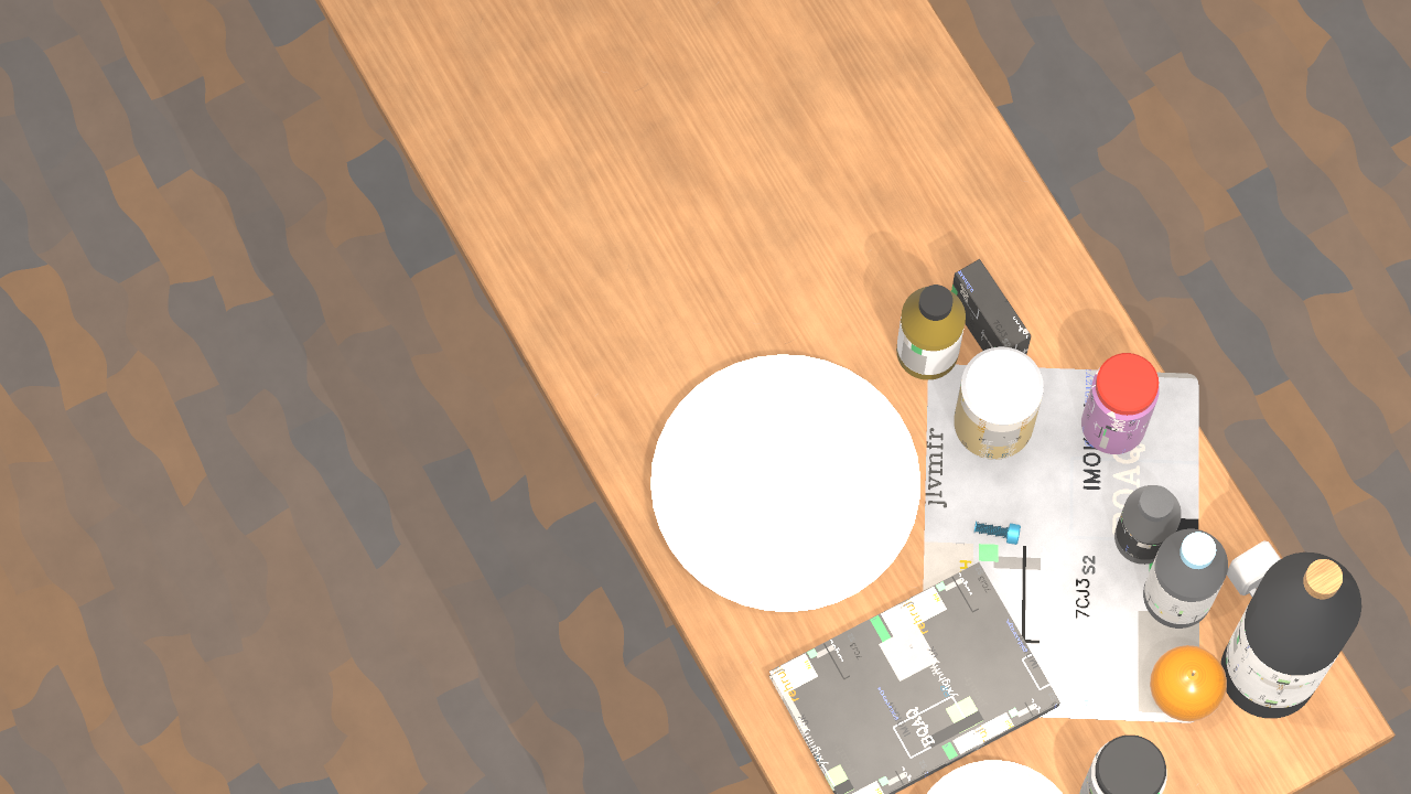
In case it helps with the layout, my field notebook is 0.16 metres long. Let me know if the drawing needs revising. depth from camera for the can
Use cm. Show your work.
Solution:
Real size ≈ 7.3 cm
Edge pixels: (958, 395), (1038, 411)
Apparent size = √((1038 − 958)² + (411 − 395)²) = 82 px
Focal length ≈ 3590 px
Distance from the camera = focal length × real size / apparent size = 3590 × 7.3 / 82 = 319.6 cm
